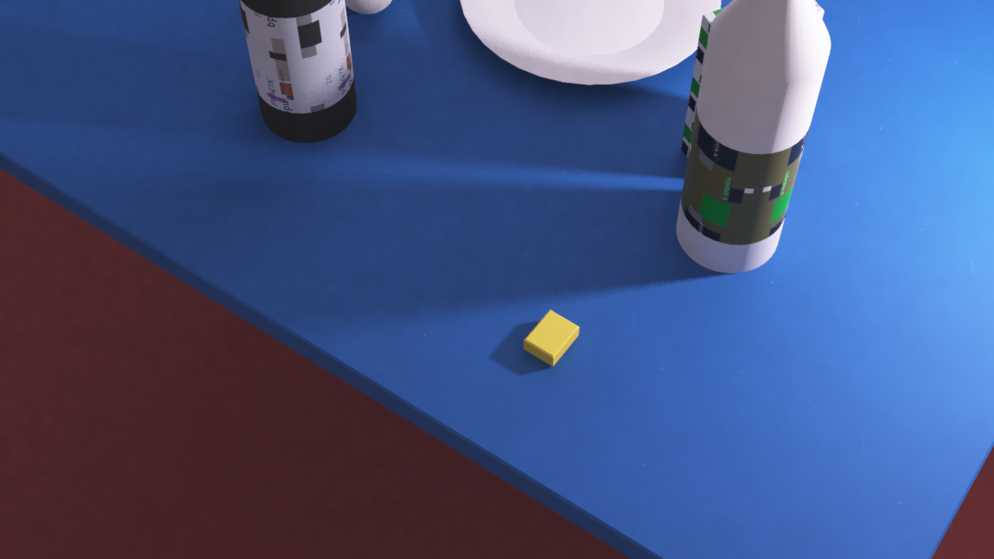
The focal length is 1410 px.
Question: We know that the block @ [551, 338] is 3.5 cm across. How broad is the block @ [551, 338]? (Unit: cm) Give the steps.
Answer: Physical span ≈ 3.5 cm (given)
There's nothing to calculate: the width is 3.5 cm.
